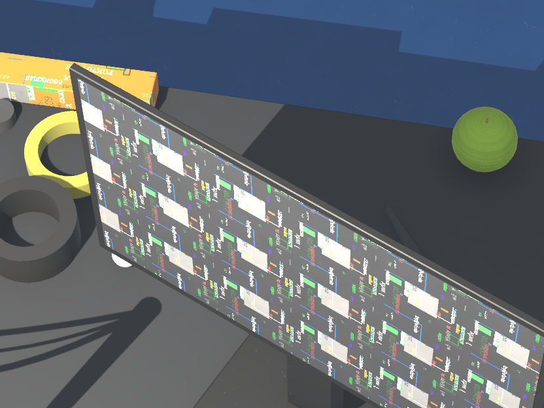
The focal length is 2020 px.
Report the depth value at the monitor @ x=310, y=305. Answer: 1.95m
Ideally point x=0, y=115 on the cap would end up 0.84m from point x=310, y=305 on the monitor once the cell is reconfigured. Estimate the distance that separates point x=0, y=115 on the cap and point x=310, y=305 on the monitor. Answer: 0.6m
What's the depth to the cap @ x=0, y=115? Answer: 2.38m
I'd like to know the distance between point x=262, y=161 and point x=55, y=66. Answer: 0.27m
